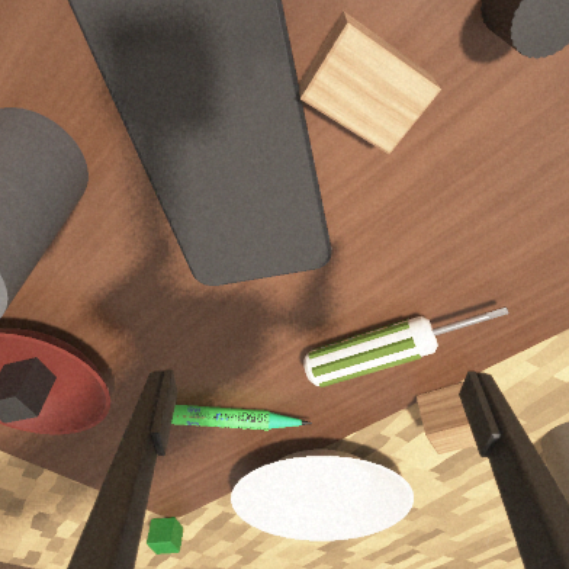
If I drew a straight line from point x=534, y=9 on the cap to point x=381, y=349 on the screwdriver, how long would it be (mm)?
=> about 166 mm
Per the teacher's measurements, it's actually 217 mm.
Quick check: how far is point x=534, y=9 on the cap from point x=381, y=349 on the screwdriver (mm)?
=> 217 mm
